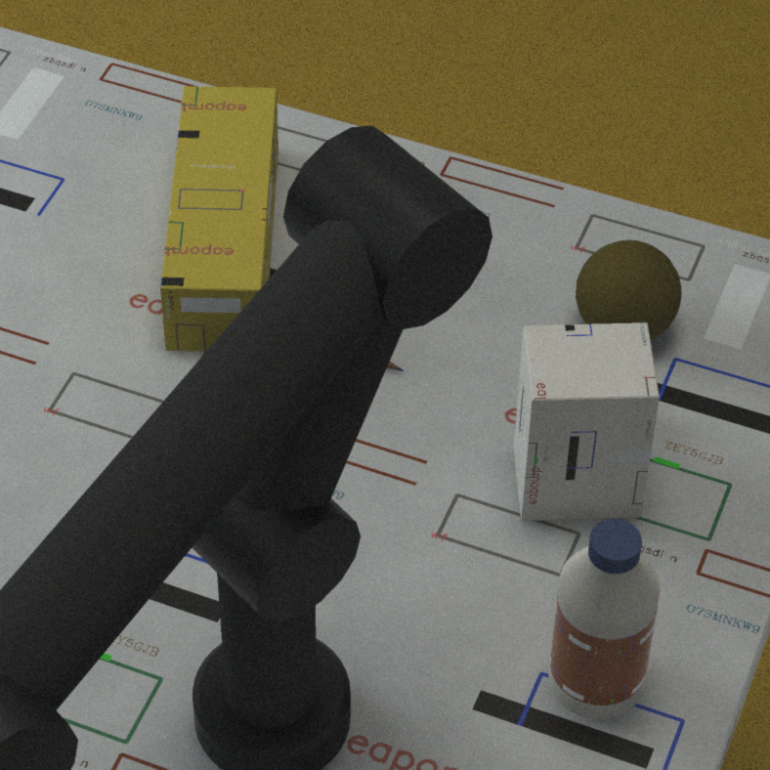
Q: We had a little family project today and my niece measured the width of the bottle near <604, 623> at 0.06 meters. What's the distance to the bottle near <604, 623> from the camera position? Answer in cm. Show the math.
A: Actual span ≈ 6.0 cm (as stated)
Endpoints: (556, 612), (654, 624)
Apparent span = sqrt((654 - 556)^2 + (624 - 612)^2) = 99 px
Focal length ≈ 2340 px
Distance = focal length * actual span / apparent span = 2340 * 6.0 / 99 = 141.8 cm
